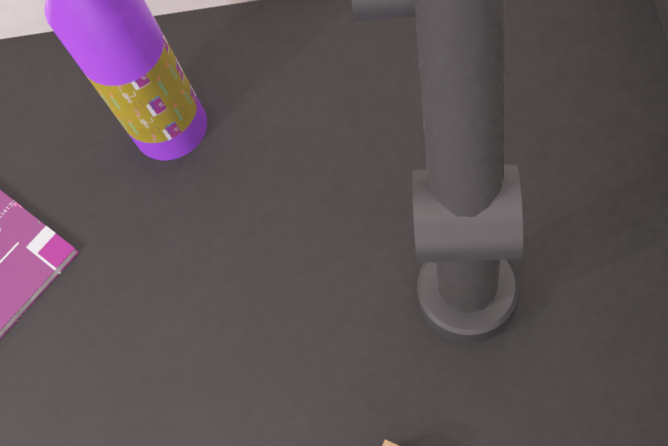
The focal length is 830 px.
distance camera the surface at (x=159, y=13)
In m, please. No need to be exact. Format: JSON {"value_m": 1.05}
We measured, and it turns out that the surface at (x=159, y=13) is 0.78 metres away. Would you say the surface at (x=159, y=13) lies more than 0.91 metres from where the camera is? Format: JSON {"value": false}
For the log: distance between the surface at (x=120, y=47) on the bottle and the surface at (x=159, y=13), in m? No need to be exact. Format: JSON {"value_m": 0.22}
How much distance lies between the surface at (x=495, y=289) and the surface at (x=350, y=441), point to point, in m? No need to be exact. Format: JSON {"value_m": 0.15}
